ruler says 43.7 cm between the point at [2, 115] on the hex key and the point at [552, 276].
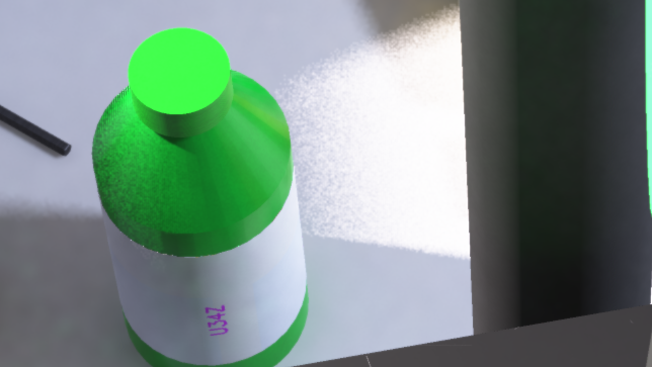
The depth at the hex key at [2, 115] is 125.2 cm.
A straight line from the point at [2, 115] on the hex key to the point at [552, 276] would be 43.7 cm long.
